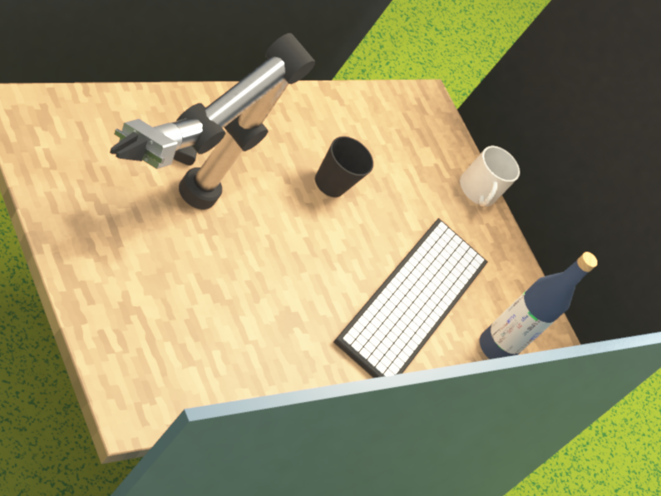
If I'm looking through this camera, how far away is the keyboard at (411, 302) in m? around 2.89 m
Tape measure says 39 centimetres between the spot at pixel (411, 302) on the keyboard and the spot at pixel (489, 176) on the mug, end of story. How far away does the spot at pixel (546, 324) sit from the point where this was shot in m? around 3.02 m
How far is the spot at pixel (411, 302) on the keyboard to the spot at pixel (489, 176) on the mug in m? 0.39 m
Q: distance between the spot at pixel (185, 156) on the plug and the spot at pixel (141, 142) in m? around 0.49 m
